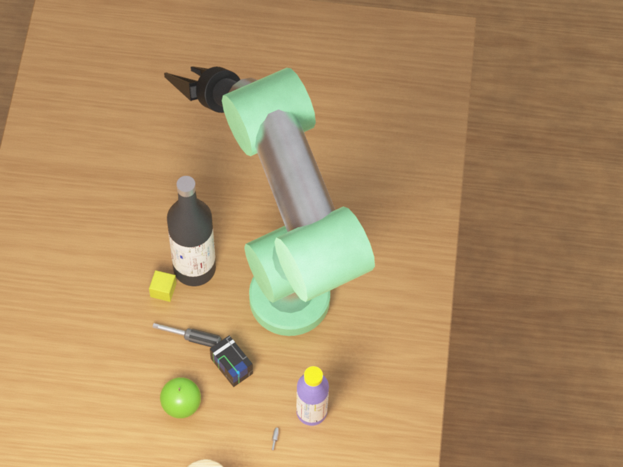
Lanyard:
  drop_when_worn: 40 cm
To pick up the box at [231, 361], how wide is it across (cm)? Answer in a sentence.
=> Measured across, the box at [231, 361] comes to 5 cm.
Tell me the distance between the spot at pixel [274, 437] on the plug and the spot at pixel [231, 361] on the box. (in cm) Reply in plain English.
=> Straight-line distance, the spot at pixel [274, 437] on the plug to the spot at pixel [231, 361] on the box: 15 cm.
